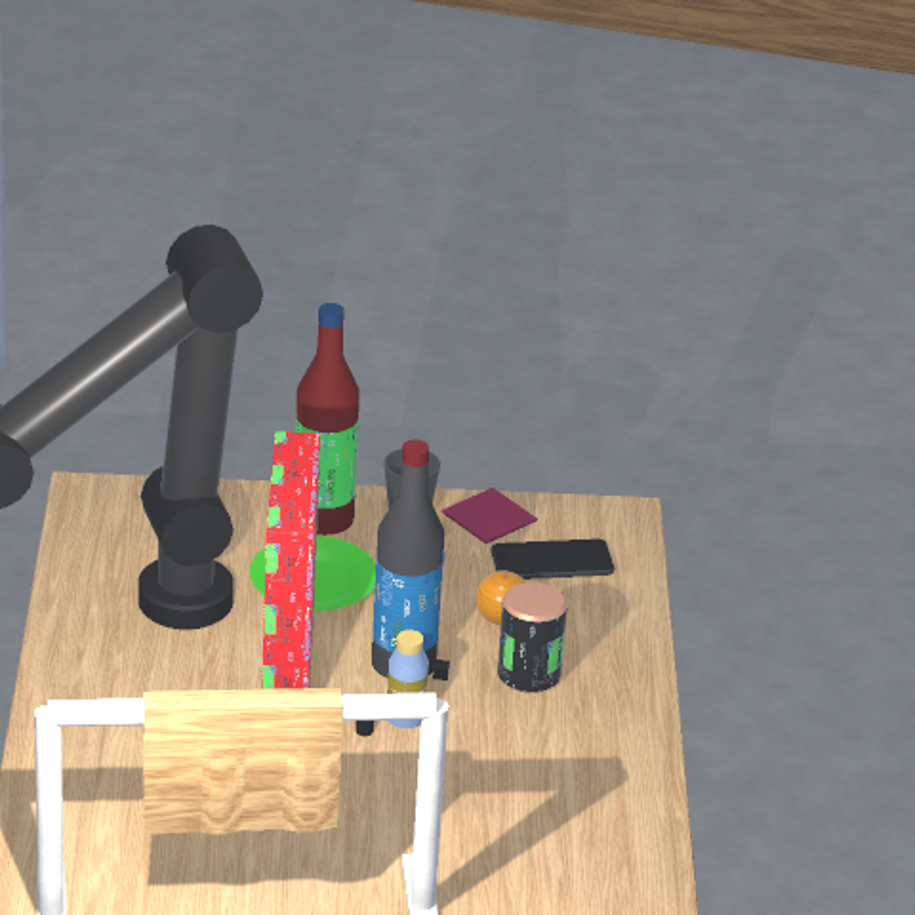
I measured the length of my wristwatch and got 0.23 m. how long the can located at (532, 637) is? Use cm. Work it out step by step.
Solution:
Distance ≈ 389.1 cm
Opposite edges: (527, 690), (536, 584)
Apparent size = sqrt((536 - 527)^2 + (690 - 584)^2) = 106 px
Focal length ≈ 3390 px
Physical size = distance * apparent size / focal length = 389.1 * 106 / 3390 = 12.2 cm
